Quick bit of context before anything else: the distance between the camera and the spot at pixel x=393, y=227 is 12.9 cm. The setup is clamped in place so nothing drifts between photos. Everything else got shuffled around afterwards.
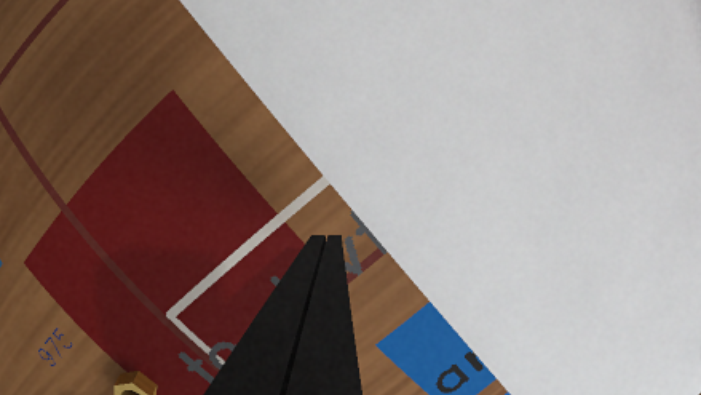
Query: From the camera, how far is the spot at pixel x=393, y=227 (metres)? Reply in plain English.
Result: It's 0.129 m, as stated.
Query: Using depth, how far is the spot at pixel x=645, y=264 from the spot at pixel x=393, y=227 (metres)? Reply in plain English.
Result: Straight line: 0.144 m.
